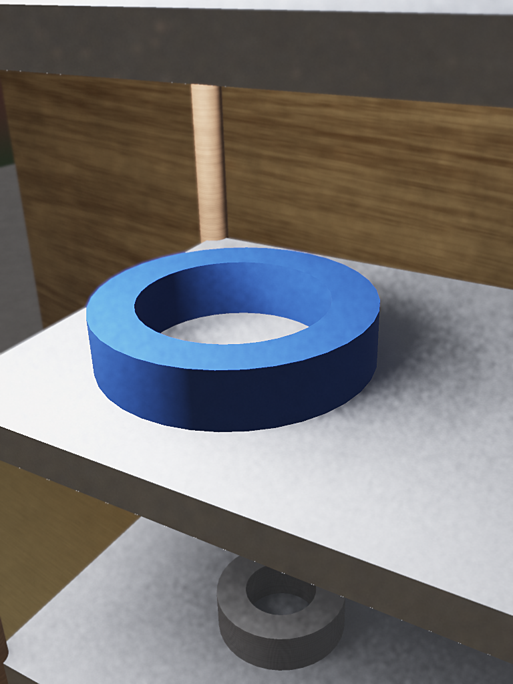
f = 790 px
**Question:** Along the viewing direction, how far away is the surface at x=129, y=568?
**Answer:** 40 cm.

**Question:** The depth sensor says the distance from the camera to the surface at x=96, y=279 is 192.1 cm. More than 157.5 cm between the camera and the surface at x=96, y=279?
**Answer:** Yep.

